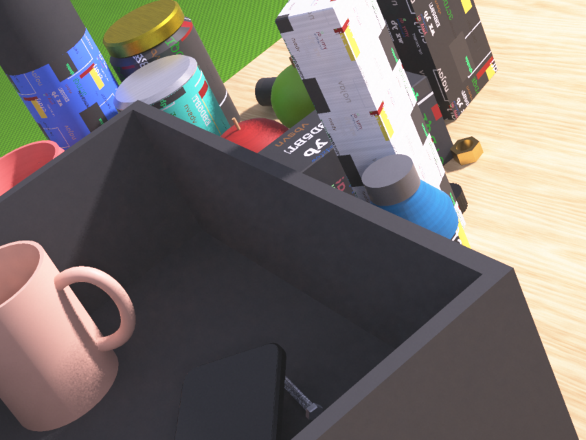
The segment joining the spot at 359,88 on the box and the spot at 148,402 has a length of 0.251 meters.
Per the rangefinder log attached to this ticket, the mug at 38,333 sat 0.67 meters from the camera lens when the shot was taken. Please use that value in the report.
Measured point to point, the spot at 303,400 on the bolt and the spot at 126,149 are 0.26 meters apart.
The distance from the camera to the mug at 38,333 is 0.67 meters.
